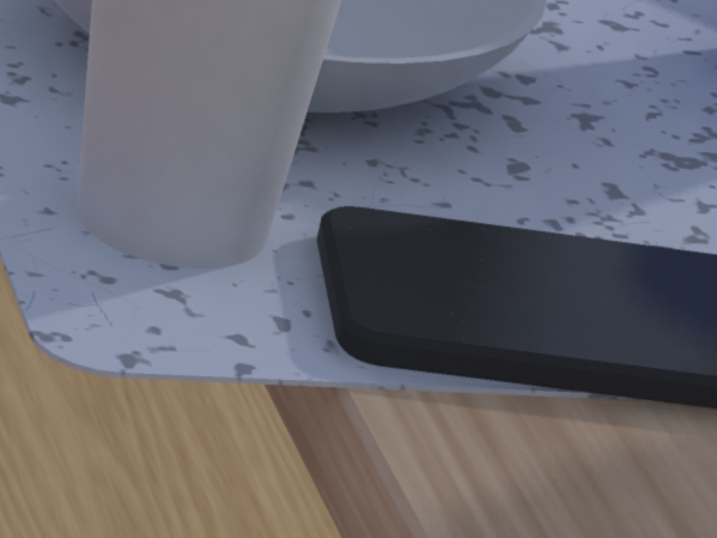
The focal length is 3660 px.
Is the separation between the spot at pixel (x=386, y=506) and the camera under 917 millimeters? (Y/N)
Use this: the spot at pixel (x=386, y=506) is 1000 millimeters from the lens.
N.
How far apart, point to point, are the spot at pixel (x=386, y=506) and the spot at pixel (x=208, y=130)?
133 millimeters.
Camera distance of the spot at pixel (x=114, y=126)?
1073 millimeters.
